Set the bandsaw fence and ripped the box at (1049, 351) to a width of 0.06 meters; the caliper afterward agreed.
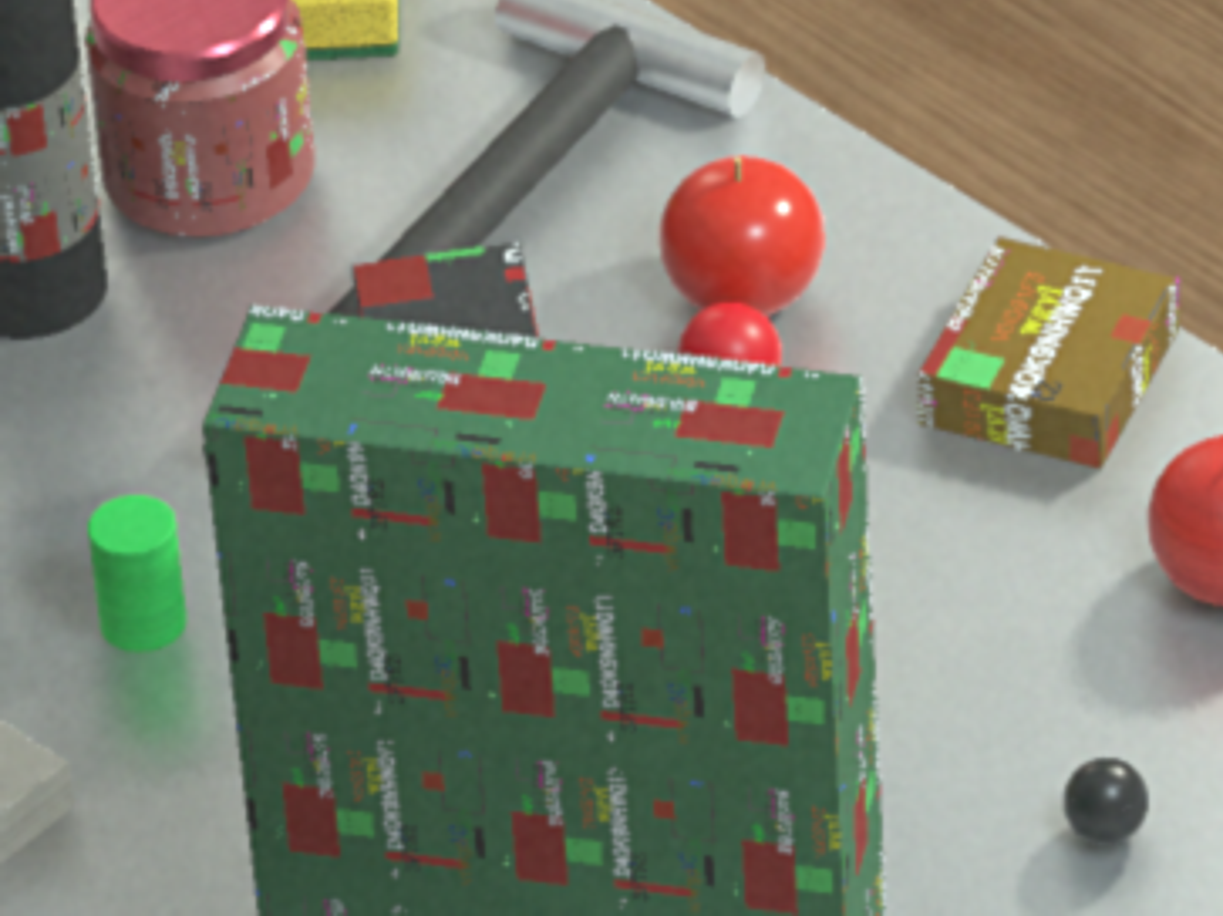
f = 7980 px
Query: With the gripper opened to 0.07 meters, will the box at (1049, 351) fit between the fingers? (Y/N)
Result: Y
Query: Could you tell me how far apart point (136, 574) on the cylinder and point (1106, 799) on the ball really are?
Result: 0.27 meters
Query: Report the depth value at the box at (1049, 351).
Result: 2.25 meters
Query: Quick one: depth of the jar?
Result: 2.28 meters
